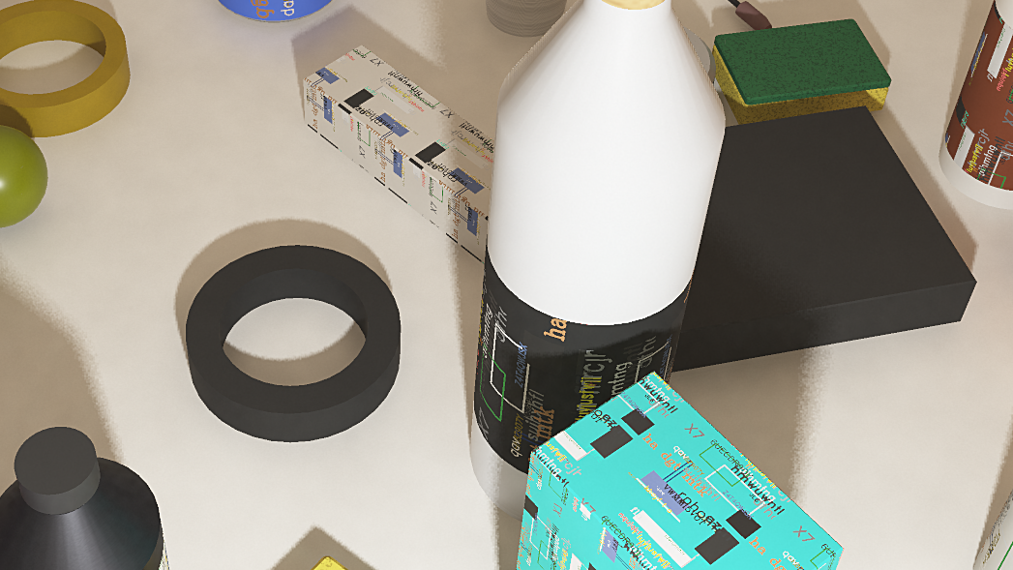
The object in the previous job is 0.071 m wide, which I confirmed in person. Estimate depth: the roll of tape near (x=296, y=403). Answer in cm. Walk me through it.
Real size ≈ 10.7 cm
Edges: (187, 343), (400, 343)
Apparent size = 400 − 187 = 213 px
Focal length ≈ 1570 px
Depth = focal length × real size ÷ apparent size = 1570 × 10.7 ÷ 213 = 78.9 cm
